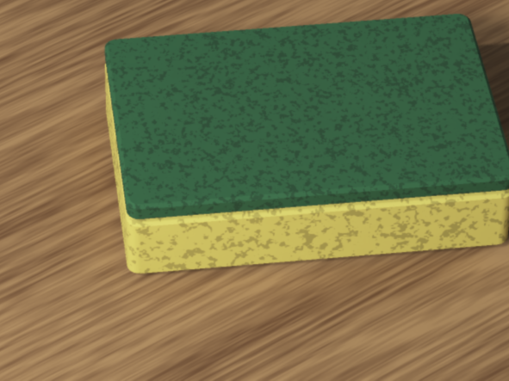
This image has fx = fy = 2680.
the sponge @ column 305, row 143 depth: 77 cm
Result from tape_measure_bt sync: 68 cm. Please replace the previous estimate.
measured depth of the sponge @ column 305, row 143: 68 cm
